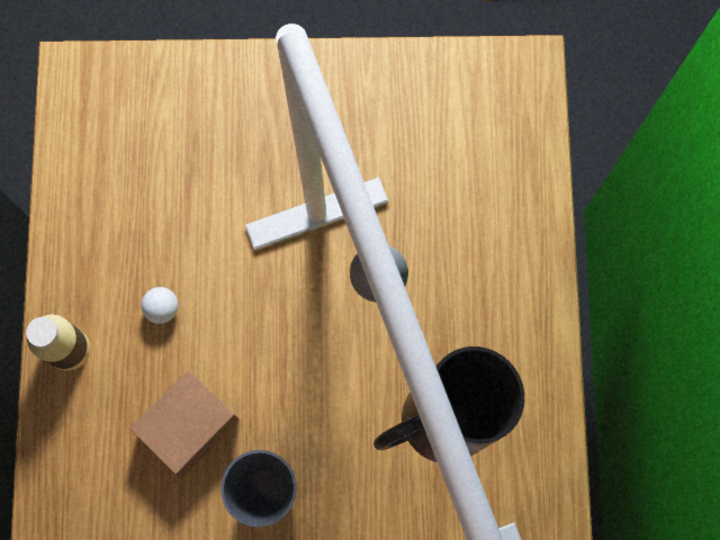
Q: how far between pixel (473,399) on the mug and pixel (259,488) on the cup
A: ~400 millimeters
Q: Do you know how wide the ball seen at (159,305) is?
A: ~38 millimeters
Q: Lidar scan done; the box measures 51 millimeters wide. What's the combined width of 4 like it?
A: 204 millimeters
